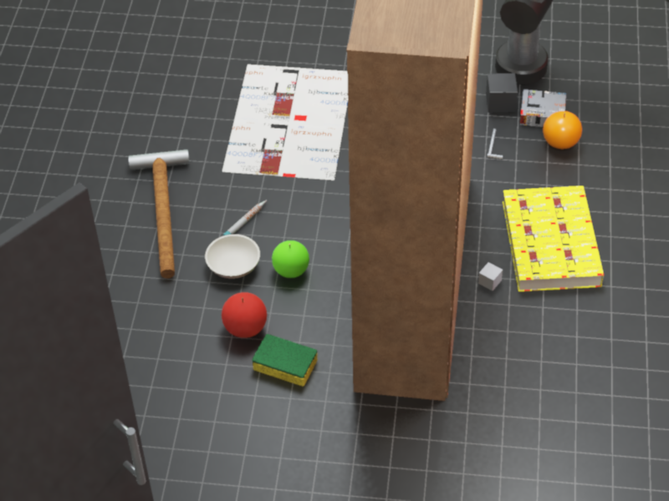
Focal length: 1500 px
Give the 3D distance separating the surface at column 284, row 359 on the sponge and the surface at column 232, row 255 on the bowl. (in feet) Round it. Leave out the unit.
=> 1
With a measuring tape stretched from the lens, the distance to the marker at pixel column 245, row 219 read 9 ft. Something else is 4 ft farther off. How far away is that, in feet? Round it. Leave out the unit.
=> 13
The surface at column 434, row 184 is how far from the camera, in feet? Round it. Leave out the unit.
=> 7
